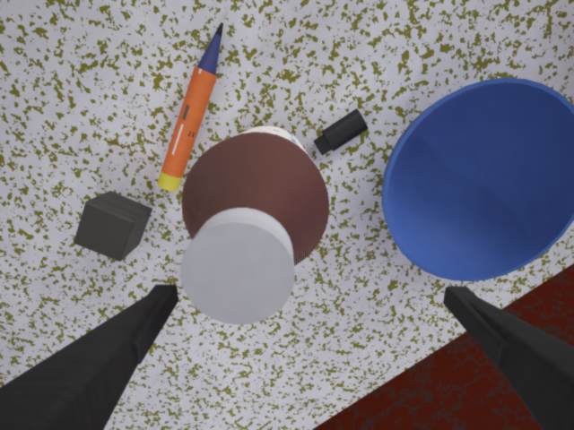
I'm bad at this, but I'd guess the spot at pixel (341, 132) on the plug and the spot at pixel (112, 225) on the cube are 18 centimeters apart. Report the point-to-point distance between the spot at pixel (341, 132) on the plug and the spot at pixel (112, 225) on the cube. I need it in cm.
~19.8 centimeters
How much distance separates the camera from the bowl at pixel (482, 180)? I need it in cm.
~27.7 centimeters
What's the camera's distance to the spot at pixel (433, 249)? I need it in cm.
~26.8 centimeters
